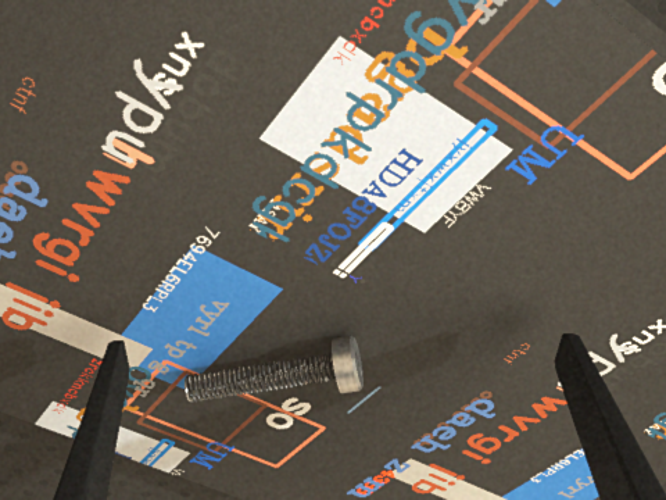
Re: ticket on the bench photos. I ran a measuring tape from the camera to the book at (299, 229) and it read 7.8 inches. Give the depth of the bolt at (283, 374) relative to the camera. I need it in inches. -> 8.7 inches.
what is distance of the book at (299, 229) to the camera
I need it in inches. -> 7.8 inches.
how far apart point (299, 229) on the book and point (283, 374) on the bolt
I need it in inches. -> 1.9 inches.
